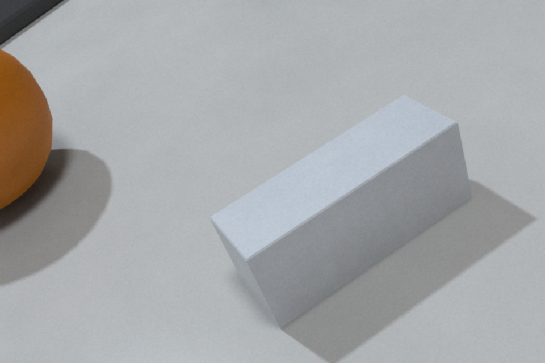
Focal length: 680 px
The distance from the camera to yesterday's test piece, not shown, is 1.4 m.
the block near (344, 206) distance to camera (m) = 0.18
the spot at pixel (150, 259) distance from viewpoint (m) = 0.23
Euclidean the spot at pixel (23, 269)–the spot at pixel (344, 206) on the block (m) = 0.14
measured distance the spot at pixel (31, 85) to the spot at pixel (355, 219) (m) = 0.16
